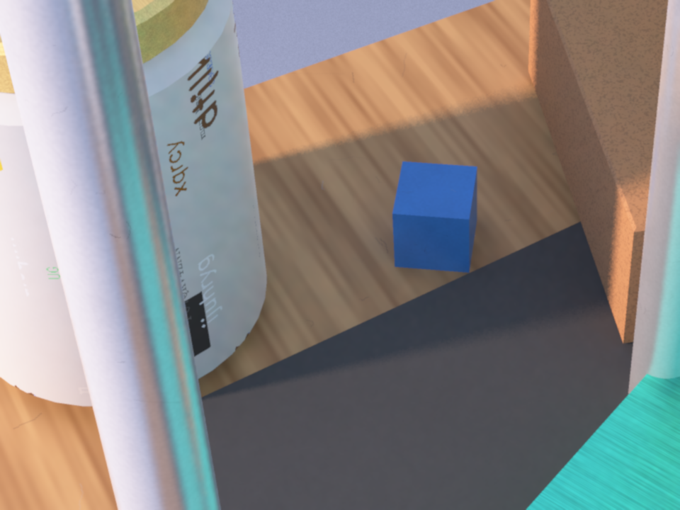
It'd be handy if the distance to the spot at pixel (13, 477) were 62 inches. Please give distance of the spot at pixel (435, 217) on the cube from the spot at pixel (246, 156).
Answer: about 2.6 inches
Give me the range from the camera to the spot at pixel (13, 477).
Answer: about 18.3 inches
